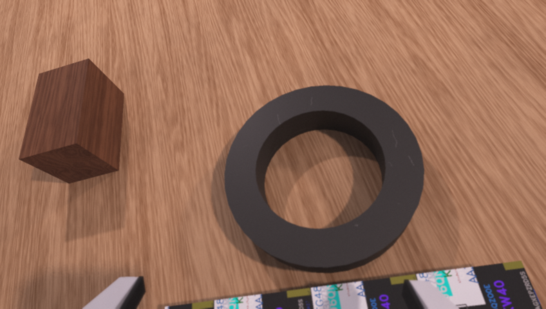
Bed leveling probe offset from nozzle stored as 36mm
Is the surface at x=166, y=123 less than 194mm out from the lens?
no
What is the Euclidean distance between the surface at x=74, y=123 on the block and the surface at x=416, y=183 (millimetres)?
roughly 219mm
